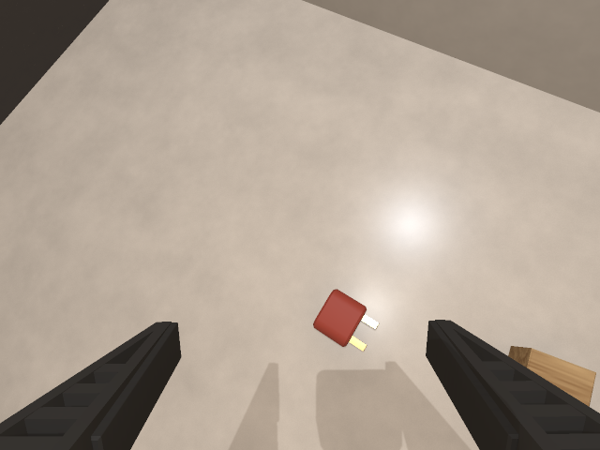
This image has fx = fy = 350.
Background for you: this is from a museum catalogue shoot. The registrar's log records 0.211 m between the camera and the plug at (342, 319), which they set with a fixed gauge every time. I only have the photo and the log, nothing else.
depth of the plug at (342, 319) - 0.211 m
